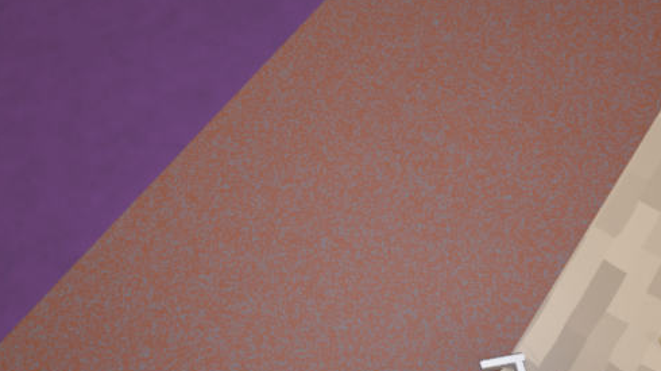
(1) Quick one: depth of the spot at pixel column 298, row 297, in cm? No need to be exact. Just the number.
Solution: 31
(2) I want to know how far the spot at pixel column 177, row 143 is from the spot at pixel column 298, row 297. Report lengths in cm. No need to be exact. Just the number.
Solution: 109
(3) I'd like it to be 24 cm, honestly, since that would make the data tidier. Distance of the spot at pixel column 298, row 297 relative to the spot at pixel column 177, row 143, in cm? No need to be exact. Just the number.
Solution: 109
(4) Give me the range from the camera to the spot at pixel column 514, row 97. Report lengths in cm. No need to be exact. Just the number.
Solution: 35
